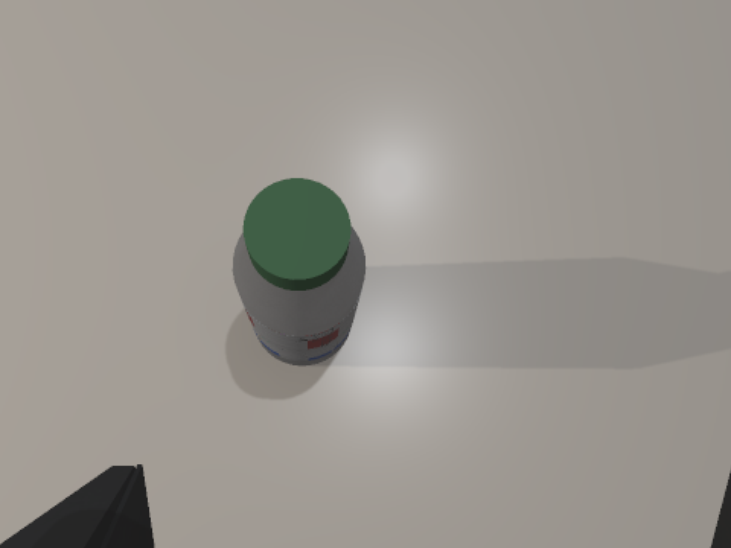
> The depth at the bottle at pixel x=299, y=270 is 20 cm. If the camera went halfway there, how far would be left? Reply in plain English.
Going by the figure you gave, it's 10 cm.
